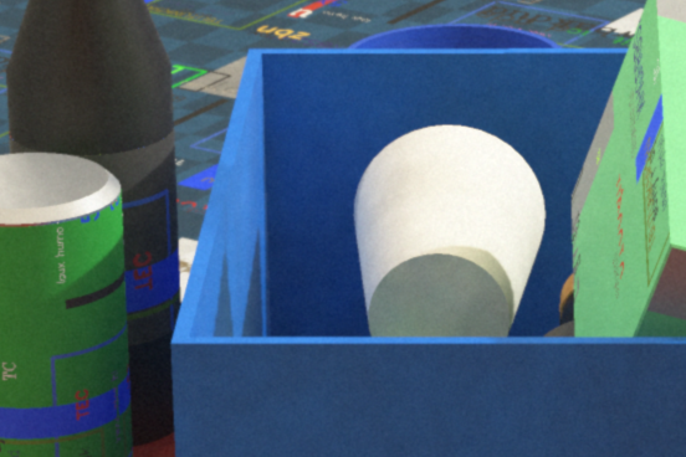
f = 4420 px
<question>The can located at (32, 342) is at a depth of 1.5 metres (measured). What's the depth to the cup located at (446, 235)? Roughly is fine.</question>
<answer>1.5 metres</answer>
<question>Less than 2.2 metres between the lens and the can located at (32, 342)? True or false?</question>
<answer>True</answer>
